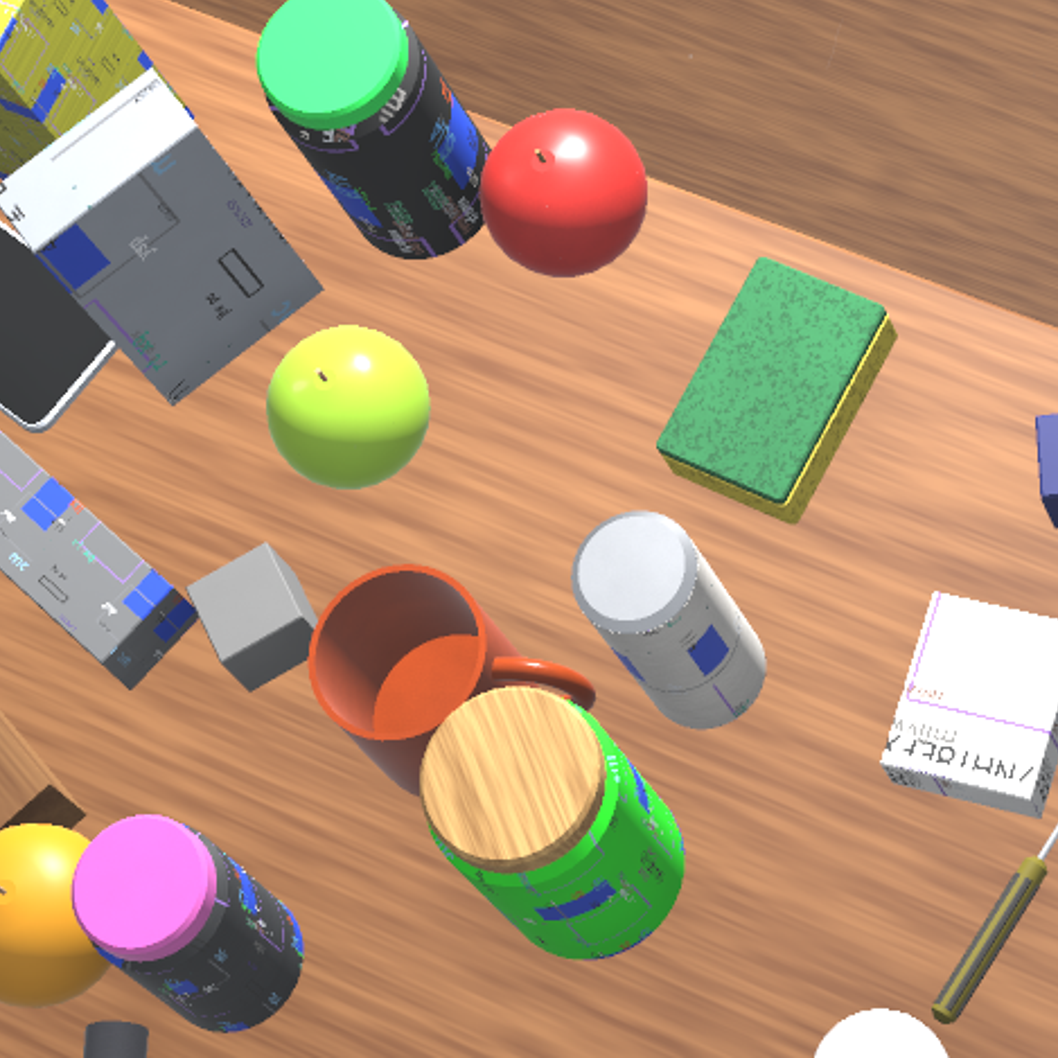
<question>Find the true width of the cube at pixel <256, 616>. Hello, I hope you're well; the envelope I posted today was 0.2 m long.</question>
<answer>about 0.05 m</answer>
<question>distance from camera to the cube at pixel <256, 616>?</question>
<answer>about 2 m</answer>
